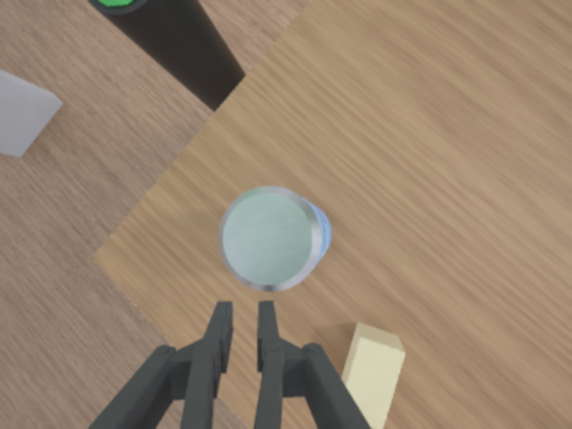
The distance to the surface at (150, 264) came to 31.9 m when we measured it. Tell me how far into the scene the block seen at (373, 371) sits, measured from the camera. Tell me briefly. Close to 24.2 cm.
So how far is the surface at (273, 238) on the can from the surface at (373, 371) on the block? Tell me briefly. I'd say 14.8 cm.
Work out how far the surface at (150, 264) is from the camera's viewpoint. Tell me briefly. It looks closer to 31.9 cm, so I'd double-check that 31.9 m.
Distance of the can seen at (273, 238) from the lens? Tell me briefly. Maybe 16.2 cm.
